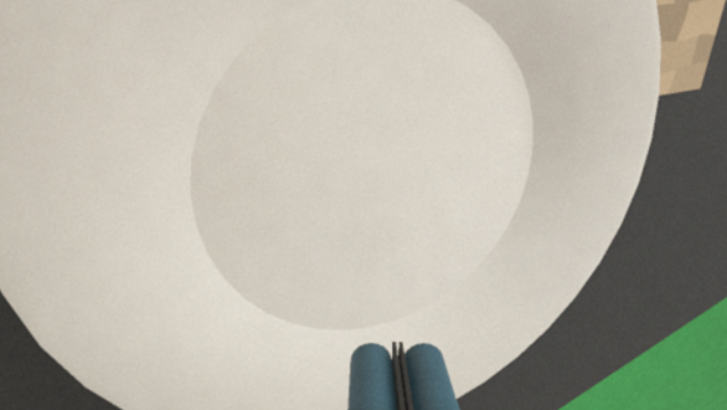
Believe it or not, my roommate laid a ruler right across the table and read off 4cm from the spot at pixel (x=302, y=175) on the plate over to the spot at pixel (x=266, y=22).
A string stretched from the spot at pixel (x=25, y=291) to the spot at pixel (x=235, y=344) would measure 5cm.
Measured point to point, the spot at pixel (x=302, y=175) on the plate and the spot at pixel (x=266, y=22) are 4cm apart.
